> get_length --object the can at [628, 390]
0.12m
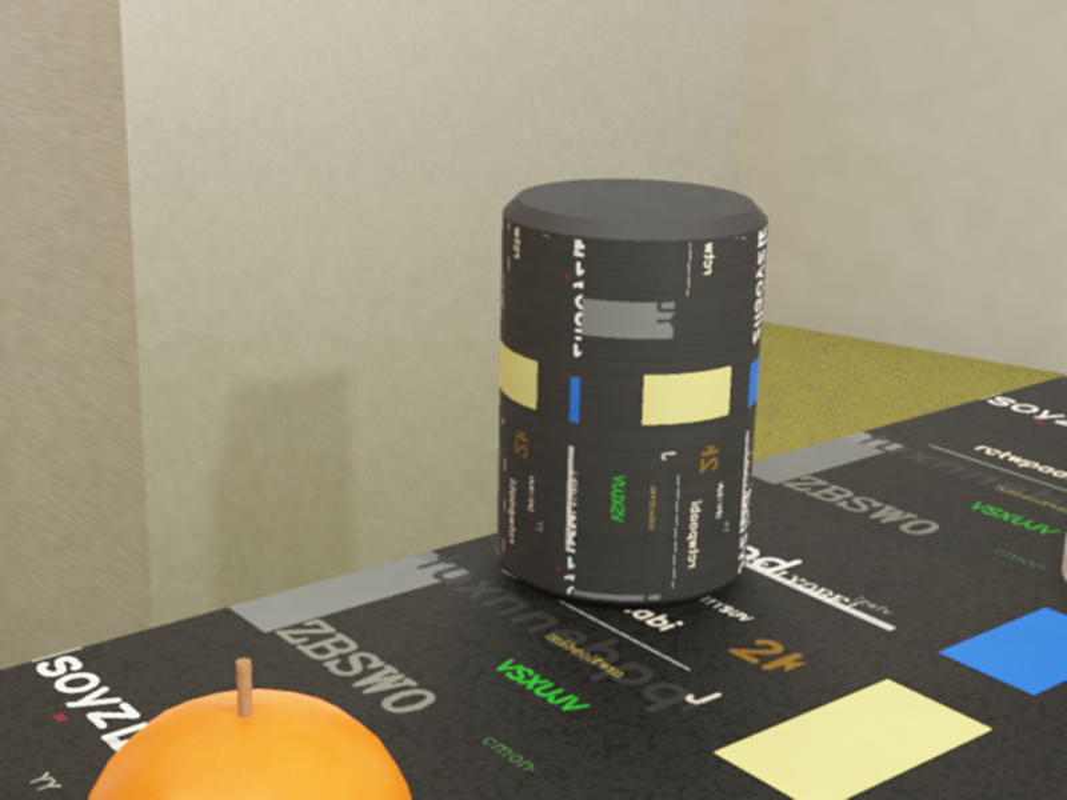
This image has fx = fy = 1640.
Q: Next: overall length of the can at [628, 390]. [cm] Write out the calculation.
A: Real span = 12.0 cm, as given
No estimate is needed, so the answer is 12.0 cm.
